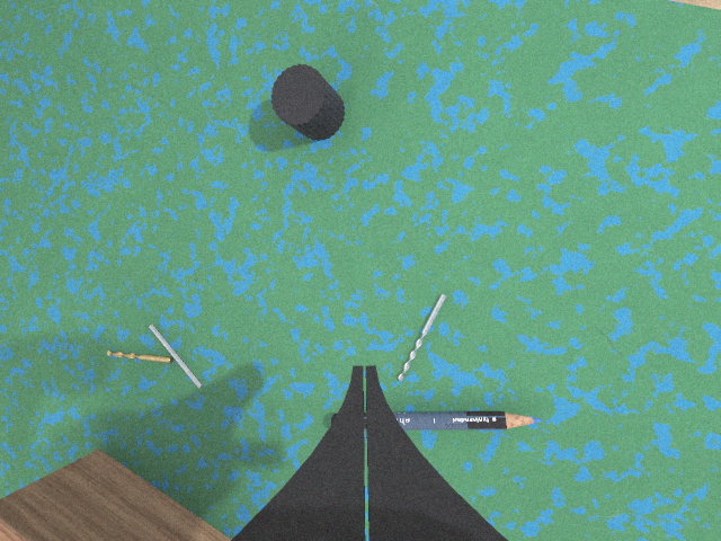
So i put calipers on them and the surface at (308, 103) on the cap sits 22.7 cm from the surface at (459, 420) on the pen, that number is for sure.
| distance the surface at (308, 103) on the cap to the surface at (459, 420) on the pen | 22.7 cm |
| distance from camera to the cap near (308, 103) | 25.2 cm |
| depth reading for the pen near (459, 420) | 25.8 cm |
